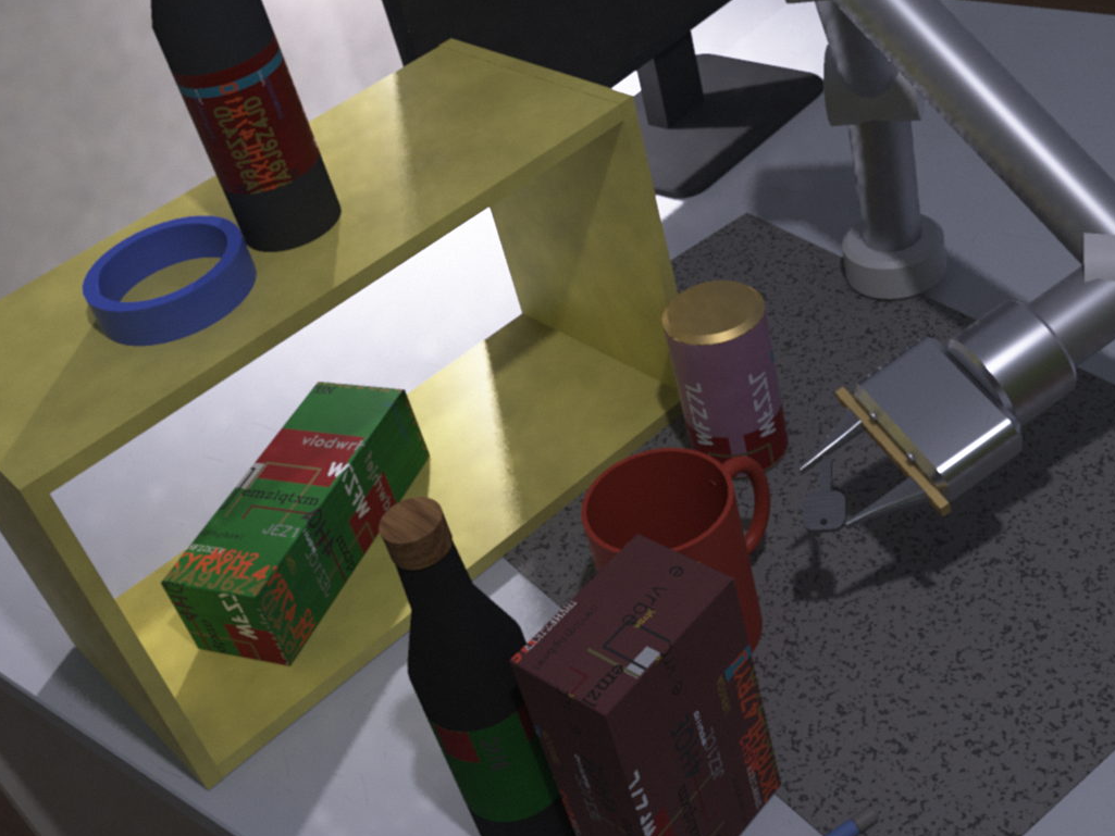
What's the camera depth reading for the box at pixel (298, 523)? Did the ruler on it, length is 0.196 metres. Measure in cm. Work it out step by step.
Actual size ≈ 19.6 cm (given)
Edge pixels: (205, 649), (405, 393)
Size in the image = √((405 - 205)² + (649 - 393)²) = 325 px
Focal length ≈ 1470 px
Distance = focal length × actual size / size in the image = 1470 × 19.6 / 325 = 88.7 cm
